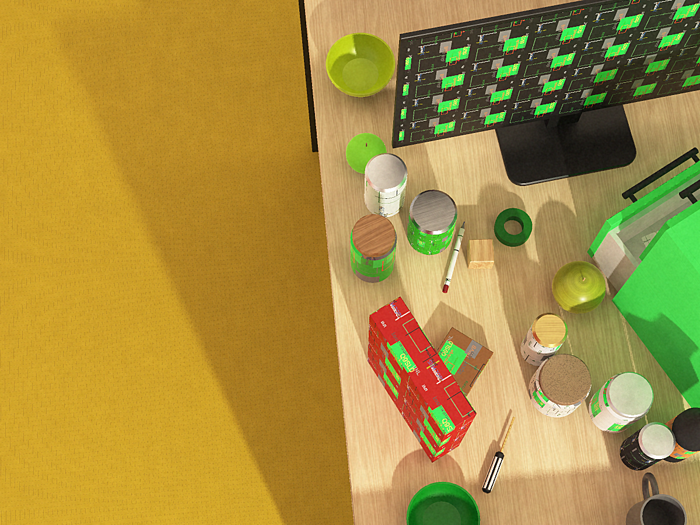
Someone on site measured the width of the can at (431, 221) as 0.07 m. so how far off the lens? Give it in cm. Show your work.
Real size: about 7.0 cm, as given
Endpoints: (408, 216), (454, 227)
Size in pixels = sqrt((454 - 408)^2 + (227 - 216)^2) = 47 px
Focal length: about 1160 px
Distance from the camera = focal length * real size / size in pixels = 1160 * 7.0 / 47 = 172.8 cm
